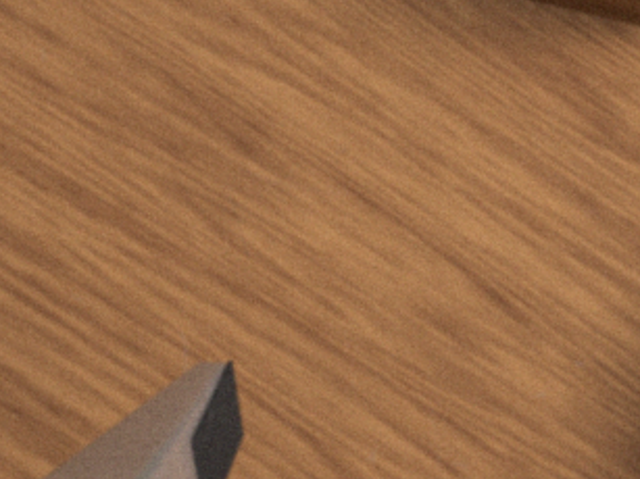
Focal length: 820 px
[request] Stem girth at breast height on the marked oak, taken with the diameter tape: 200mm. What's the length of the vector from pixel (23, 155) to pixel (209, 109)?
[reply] About 59mm
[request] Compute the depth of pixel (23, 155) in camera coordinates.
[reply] About 277mm
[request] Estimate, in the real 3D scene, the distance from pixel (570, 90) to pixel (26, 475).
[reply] About 215mm
